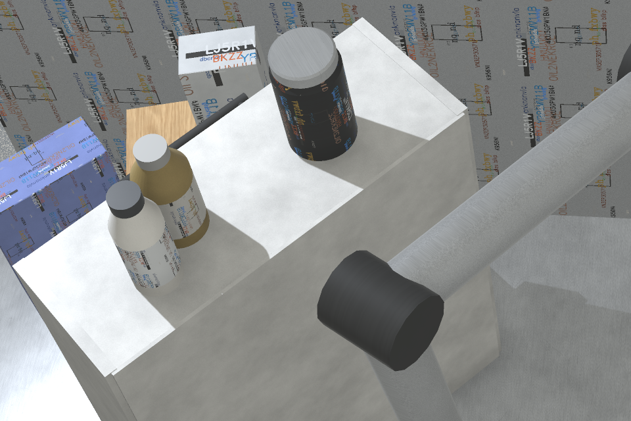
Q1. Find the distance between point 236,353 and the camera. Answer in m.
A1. 1.55

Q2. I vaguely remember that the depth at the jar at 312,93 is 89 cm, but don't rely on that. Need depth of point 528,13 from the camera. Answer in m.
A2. 2.16

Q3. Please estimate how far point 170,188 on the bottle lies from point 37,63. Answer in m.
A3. 1.04

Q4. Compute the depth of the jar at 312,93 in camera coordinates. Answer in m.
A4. 1.45

